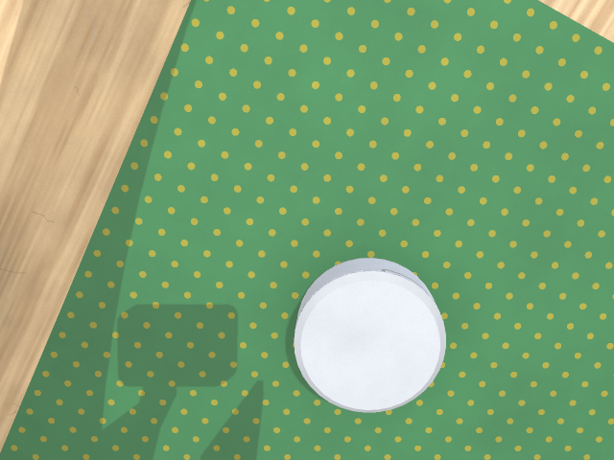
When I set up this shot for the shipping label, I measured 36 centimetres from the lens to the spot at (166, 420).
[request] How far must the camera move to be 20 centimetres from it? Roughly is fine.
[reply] That would be 16 centimetres.
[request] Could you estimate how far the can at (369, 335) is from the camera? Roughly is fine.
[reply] 30 centimetres from the camera.
